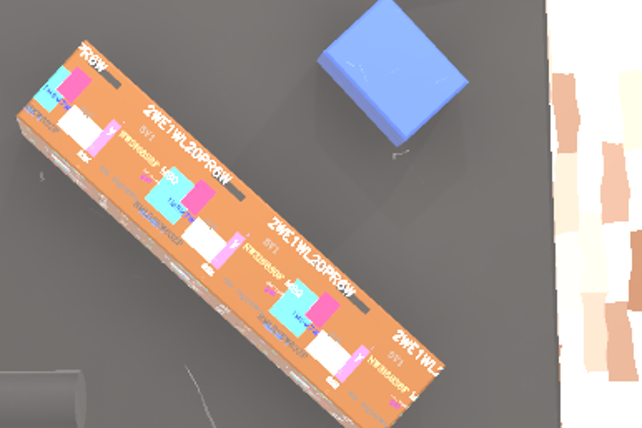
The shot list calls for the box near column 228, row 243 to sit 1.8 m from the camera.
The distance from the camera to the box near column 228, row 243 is 1.037 m.
